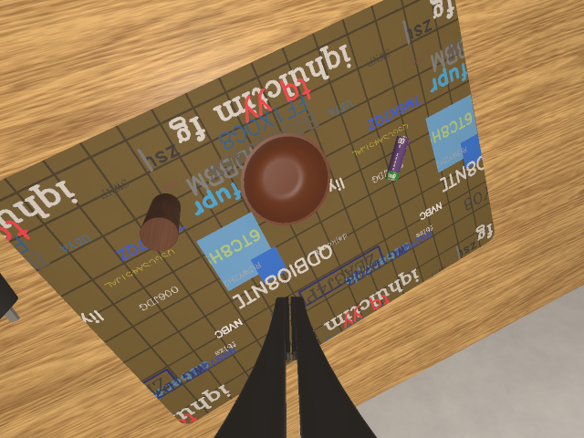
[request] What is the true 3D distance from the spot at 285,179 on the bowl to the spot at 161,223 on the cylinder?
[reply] ~143 mm
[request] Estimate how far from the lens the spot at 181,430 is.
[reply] ~410 mm
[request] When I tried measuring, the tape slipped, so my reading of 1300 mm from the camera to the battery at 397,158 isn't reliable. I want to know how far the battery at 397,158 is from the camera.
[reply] ~366 mm
